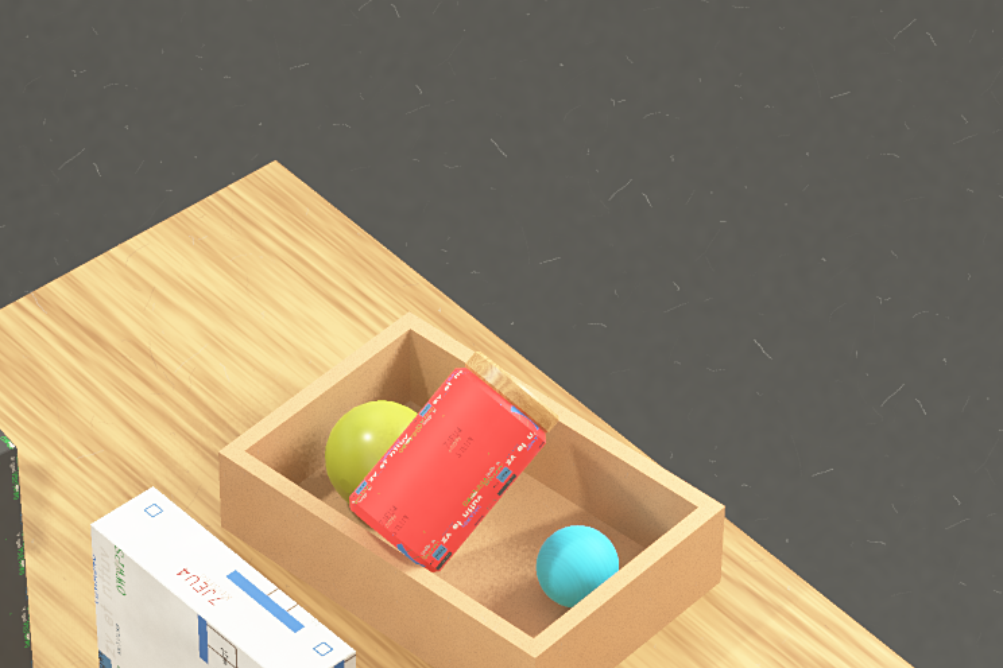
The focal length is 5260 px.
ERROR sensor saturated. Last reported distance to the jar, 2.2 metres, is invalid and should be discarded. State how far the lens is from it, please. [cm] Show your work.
True size ≈ 8.1 cm
Endpoints: (408, 424), (499, 499)
Size in the image = √((499 − 408)² + (499 − 424)²) = 118 px
Distance = focal length × true size / size in the image = 5260 × 8.1 / 118 = 361.1 cm
